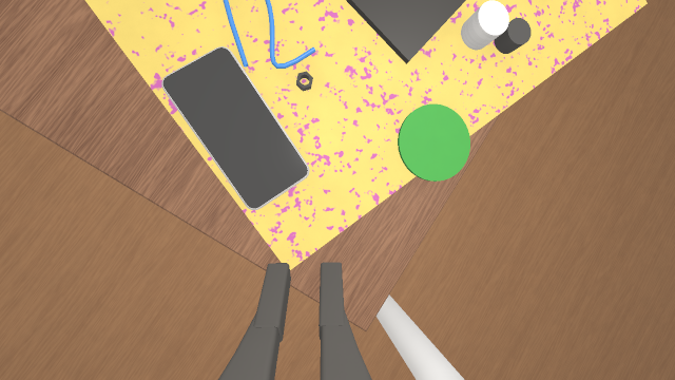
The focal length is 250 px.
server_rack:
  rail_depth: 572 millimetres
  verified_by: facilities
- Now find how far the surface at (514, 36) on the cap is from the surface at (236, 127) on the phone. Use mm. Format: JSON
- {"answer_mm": 327}
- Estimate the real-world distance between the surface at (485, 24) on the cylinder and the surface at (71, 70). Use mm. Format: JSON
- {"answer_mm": 421}
